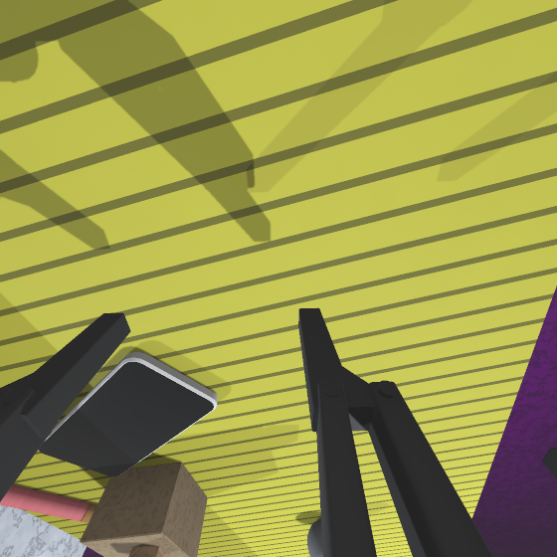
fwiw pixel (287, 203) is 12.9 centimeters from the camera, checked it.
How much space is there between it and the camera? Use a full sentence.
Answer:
The range from the camera to pixel (287, 203) is 12.9 centimeters.
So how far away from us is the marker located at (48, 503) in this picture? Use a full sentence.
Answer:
The range from the camera to the marker located at (48, 503) is 27 centimeters.
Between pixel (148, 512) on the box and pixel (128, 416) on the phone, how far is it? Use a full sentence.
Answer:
The direct distance between pixel (128, 416) on the phone and pixel (148, 512) on the box works out to 10.4 centimeters.
